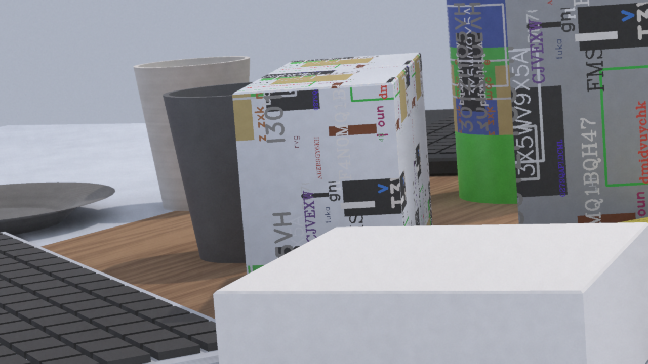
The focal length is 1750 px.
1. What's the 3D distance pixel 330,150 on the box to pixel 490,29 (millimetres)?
320 mm
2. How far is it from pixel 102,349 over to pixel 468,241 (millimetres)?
138 mm
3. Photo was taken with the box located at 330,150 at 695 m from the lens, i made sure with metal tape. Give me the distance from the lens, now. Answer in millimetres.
About 695 mm, going by the photo. Is 695 m a typo?
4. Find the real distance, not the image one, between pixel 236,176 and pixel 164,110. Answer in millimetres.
202 mm
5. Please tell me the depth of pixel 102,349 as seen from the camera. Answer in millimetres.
634 mm
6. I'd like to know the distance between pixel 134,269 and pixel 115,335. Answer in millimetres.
224 mm
